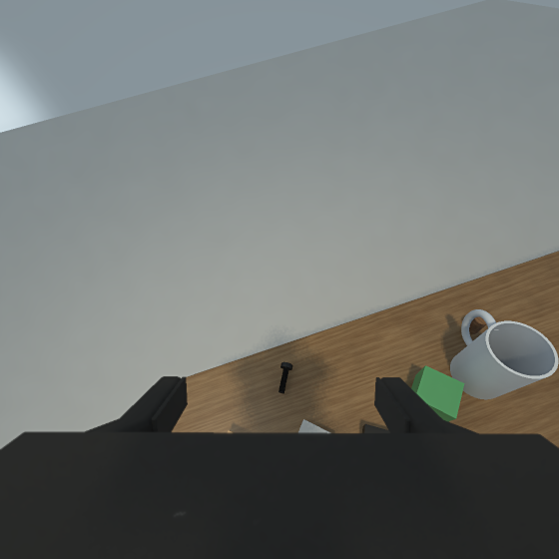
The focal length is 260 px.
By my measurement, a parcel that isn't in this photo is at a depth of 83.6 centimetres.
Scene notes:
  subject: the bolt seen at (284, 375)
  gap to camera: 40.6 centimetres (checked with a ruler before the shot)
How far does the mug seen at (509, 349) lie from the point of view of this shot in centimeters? 34.7 cm
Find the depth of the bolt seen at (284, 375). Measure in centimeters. 40.6 cm
